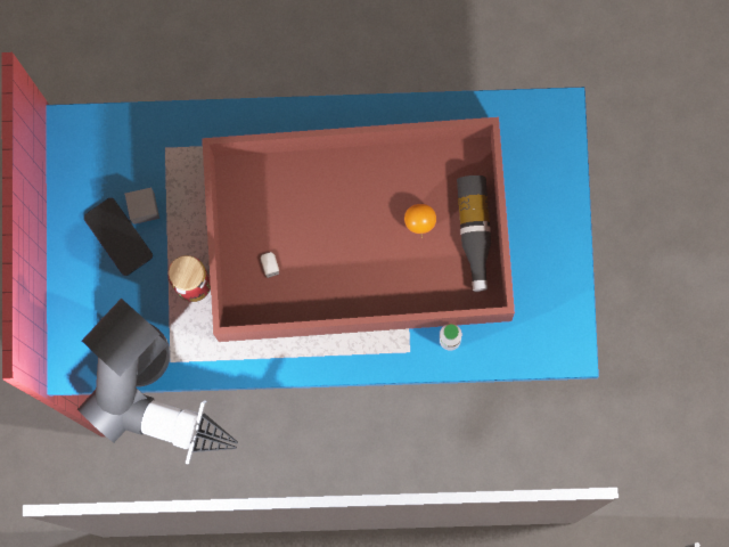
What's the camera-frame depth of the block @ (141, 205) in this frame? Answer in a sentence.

The depth of the block @ (141, 205) is 14.1 ft.

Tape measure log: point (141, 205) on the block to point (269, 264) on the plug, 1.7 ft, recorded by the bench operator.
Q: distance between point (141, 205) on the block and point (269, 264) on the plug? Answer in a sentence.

The Euclidean distance from point (141, 205) on the block to point (269, 264) on the plug measures 1.7 ft.

